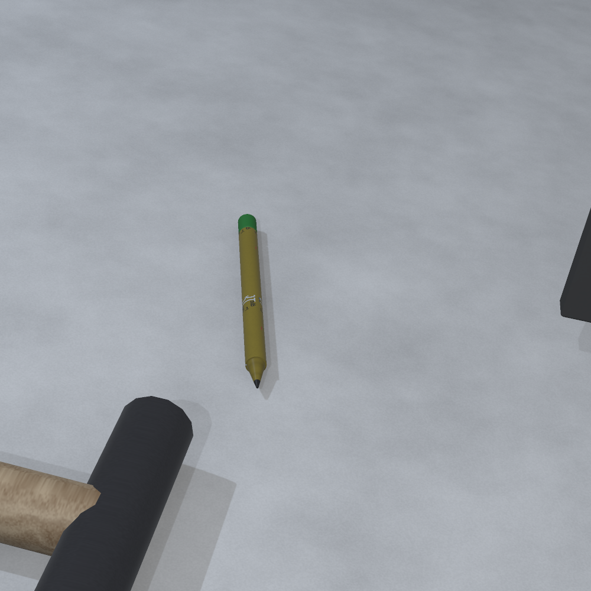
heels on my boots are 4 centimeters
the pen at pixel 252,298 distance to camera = 56 centimeters
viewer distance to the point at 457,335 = 58 centimeters
